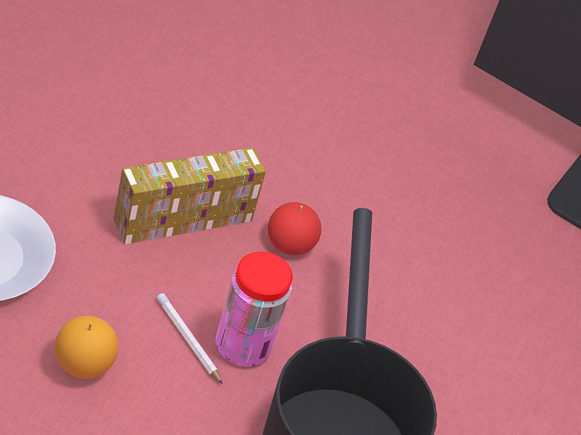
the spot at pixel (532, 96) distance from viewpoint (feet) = 6.1
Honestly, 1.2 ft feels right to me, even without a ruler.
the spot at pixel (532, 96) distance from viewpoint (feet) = 6.1
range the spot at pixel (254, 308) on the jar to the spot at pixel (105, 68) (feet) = 1.7
